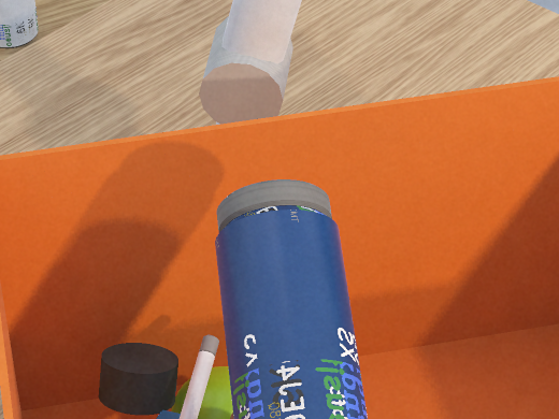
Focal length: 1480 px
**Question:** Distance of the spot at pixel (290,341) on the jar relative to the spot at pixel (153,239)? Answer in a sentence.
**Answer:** The direct distance between the spot at pixel (290,341) on the jar and the spot at pixel (153,239) works out to 8.3 inches.

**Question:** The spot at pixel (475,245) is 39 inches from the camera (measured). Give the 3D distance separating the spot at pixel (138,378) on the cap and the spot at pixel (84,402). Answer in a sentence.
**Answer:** From the spot at pixel (138,378) on the cap to the spot at pixel (84,402) it is 4.2 inches.

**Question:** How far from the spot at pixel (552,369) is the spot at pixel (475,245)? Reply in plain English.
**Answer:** Straight-line distance, the spot at pixel (475,245) to the spot at pixel (552,369): 4.3 inches.

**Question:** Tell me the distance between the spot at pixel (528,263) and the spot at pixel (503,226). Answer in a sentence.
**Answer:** Measured in 3D, the distance from the spot at pixel (528,263) to the spot at pixel (503,226) is 1.7 inches.

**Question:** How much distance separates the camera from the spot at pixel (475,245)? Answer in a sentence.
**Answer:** Along the camera's viewing axis, the spot at pixel (475,245) is 39 inches out.

